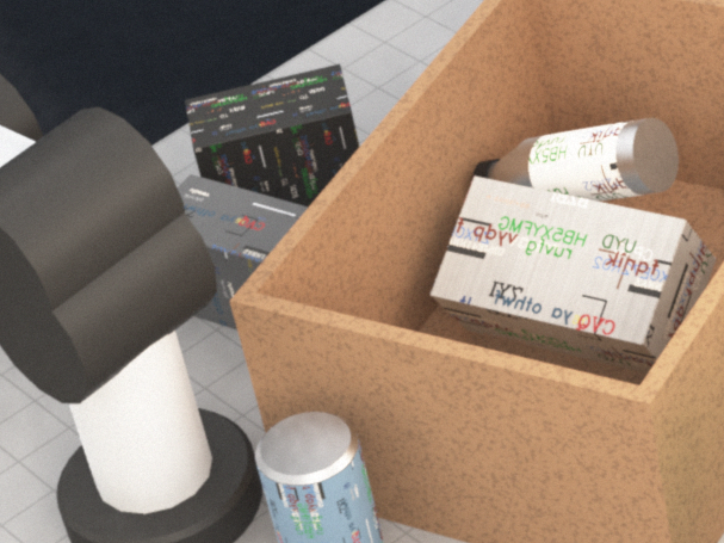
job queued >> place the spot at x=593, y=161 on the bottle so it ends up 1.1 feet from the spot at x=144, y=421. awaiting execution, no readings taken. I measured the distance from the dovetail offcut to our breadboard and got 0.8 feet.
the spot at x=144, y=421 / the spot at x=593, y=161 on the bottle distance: 1.2 feet
